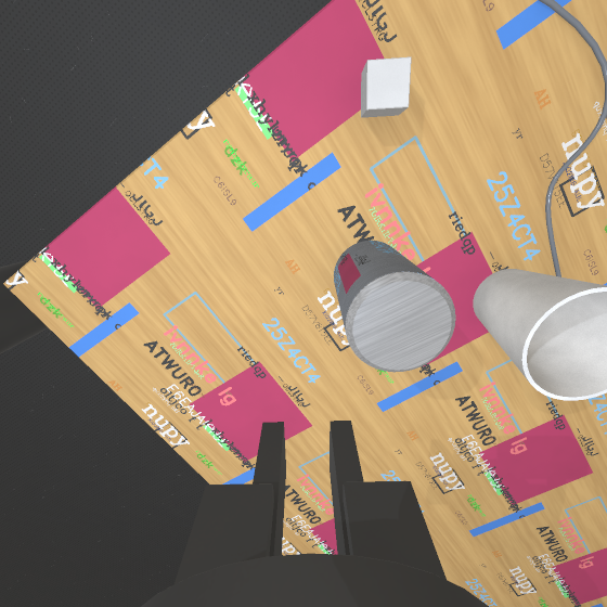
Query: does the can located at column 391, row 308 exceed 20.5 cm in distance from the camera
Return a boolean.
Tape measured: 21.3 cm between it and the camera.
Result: true
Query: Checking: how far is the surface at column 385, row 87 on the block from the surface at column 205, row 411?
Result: 40.2 cm
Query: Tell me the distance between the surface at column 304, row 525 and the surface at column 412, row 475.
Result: 18.3 cm
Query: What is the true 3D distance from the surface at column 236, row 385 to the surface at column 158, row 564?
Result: 210 cm
